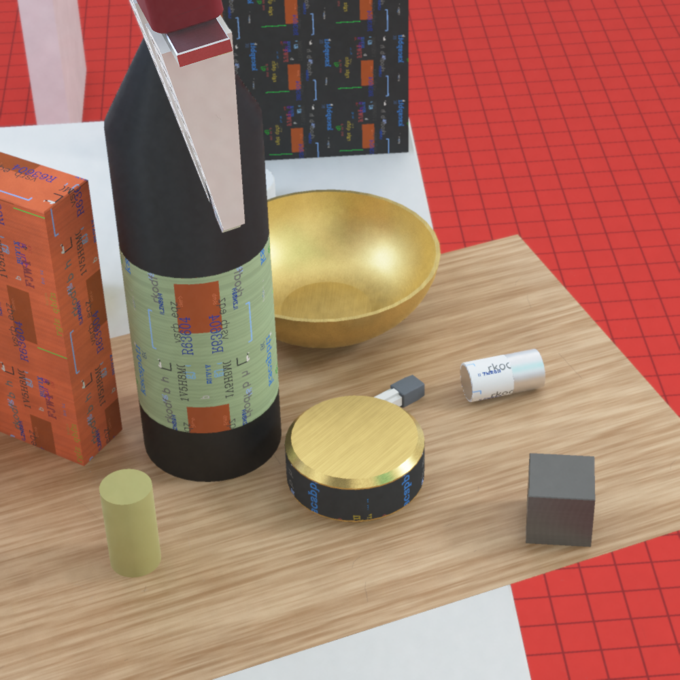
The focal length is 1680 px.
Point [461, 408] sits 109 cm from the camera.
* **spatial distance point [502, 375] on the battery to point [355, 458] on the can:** 13 cm
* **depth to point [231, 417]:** 101 cm
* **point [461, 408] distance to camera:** 109 cm
